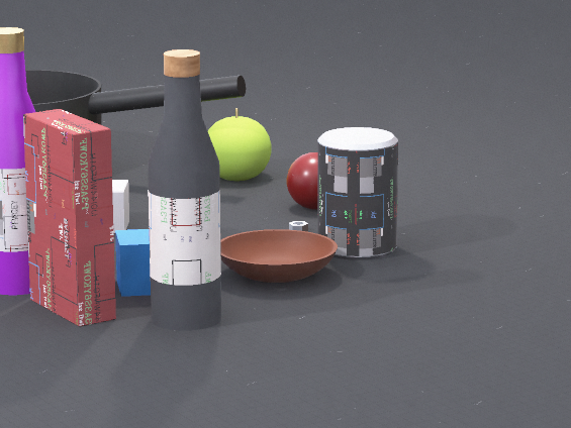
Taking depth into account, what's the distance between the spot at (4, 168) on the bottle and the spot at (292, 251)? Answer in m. around 0.29 metres
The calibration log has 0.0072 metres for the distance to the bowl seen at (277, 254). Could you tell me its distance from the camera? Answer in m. Roughly 2.06 metres. The 0.0072 metres figure must have the wrong number or unit.
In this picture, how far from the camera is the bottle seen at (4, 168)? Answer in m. around 1.94 metres
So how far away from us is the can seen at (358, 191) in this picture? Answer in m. around 2.05 metres
